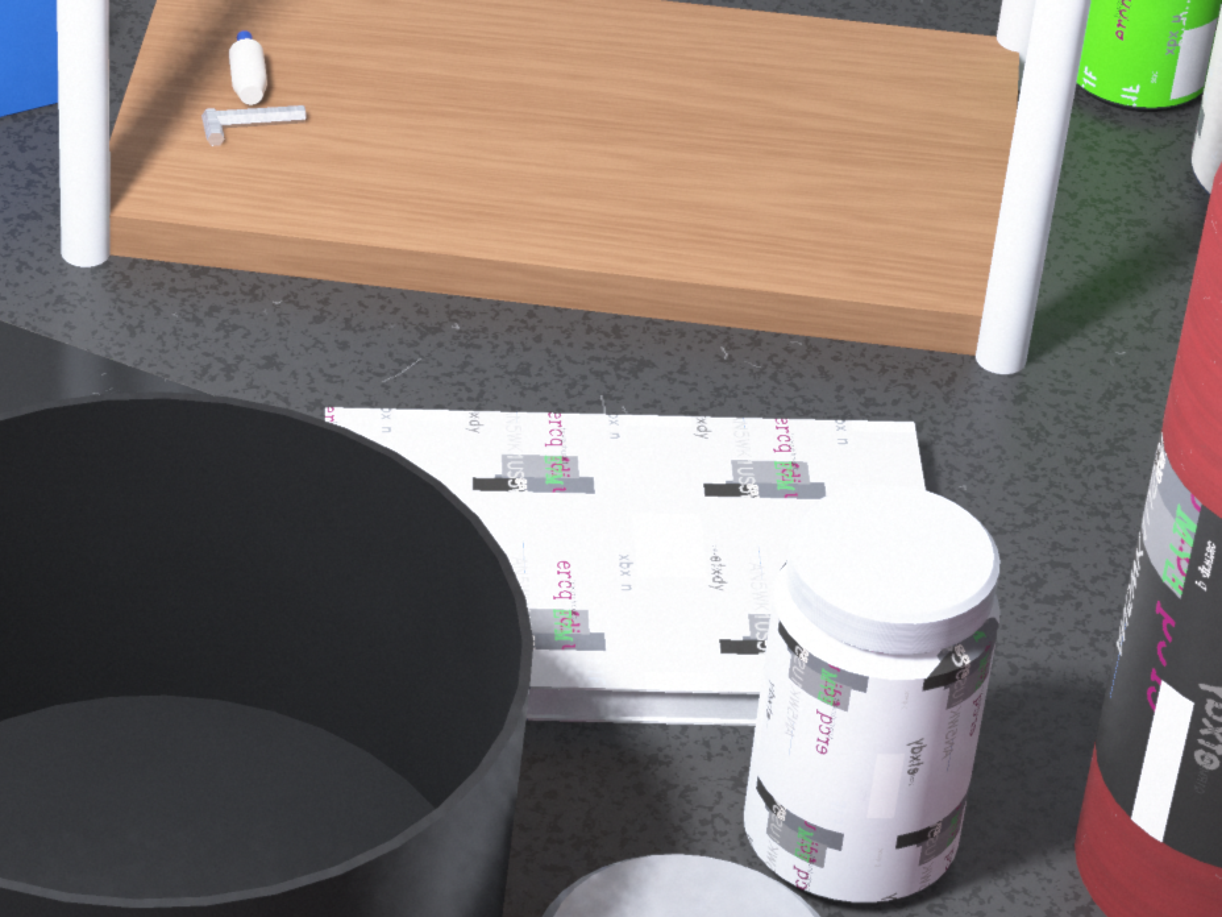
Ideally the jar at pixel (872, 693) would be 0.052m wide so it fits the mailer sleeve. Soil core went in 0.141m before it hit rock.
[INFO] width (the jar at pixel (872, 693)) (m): 0.06
